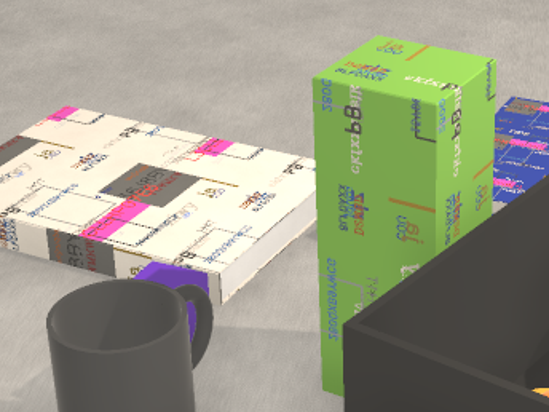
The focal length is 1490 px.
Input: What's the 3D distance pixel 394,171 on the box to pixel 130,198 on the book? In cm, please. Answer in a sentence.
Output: The 3D distance between pixel 394,171 on the box and pixel 130,198 on the book comes to 31.2 cm.
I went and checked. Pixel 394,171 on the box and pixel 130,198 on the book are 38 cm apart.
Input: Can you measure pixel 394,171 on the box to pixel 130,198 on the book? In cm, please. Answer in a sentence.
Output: The distance from pixel 394,171 on the box to pixel 130,198 on the book is 38 cm.
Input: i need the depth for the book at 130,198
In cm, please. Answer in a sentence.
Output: The book at 130,198 has a depth from the camera of 125.3 cm.
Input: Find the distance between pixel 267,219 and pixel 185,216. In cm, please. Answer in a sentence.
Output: A string stretched from pixel 267,219 to pixel 185,216 would measure 6.7 cm.
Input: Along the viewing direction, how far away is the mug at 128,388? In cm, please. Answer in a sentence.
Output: The mug at 128,388 sits 93.7 cm from the camera.
